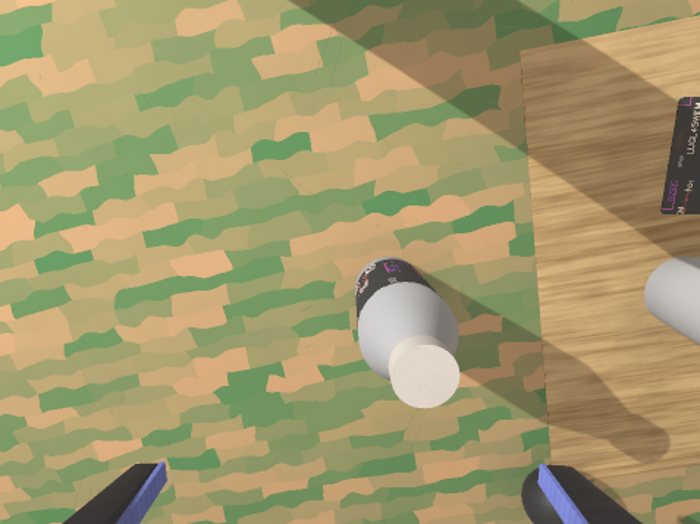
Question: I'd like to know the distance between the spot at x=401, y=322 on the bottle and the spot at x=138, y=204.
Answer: 0.252 meters

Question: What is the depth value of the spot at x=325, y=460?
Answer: 0.385 meters

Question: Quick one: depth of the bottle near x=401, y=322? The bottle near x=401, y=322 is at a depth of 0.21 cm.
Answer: Roughly 0.213 meters. The 0.21 cm figure must have the wrong number or unit.

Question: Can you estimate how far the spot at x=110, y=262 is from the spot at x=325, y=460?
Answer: 0.257 meters

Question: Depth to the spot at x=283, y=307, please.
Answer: 0.363 meters

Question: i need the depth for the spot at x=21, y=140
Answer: 0.341 meters

